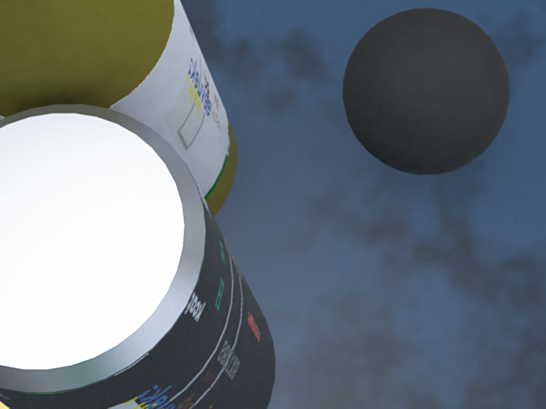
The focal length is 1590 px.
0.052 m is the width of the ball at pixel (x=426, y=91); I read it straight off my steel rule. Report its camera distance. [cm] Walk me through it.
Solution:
Actual size = 5.2 cm (your figure)
Edge pixels: (342, 91), (509, 91)
Size in pixels = 509 − 342 = 167 px
Distance from the camera = focal length × actual size / size in pixels = 1590 × 5.2 / 167 = 49.5 cm
